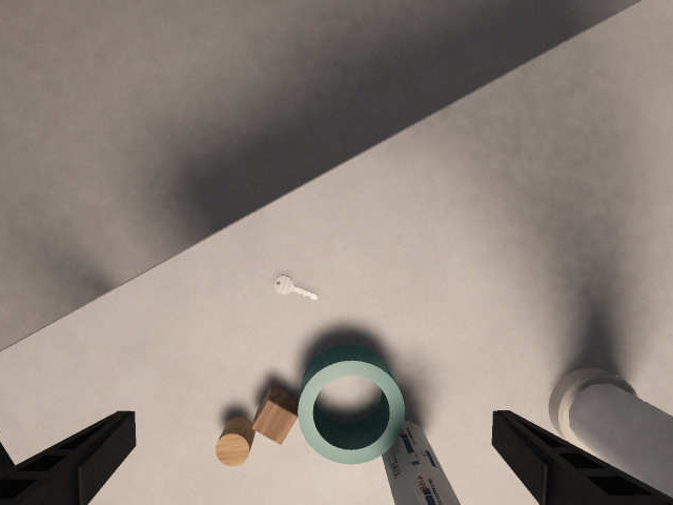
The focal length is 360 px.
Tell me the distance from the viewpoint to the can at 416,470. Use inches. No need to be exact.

13 inches.

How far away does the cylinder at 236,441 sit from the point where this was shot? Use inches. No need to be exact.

15 inches.

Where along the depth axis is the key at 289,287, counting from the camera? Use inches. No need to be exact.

15 inches.

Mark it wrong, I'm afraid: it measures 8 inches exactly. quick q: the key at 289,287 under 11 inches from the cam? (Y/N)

Y.

